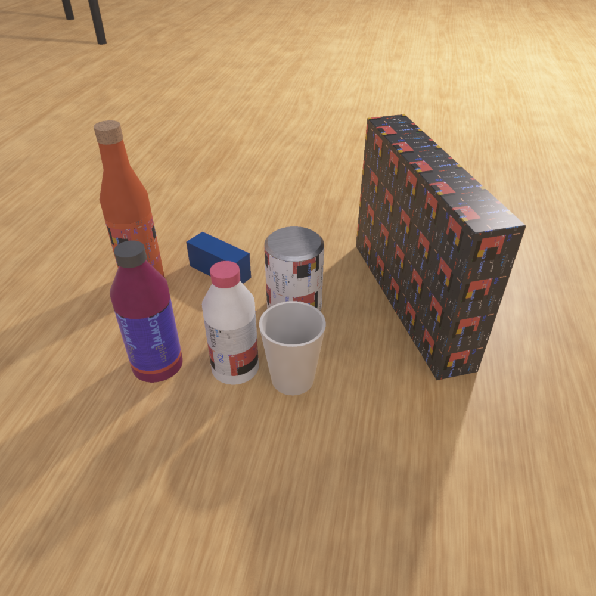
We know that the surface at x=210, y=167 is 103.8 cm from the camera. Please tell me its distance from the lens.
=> 103.8 cm
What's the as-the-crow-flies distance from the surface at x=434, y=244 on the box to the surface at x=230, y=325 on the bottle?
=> roughly 23.5 cm
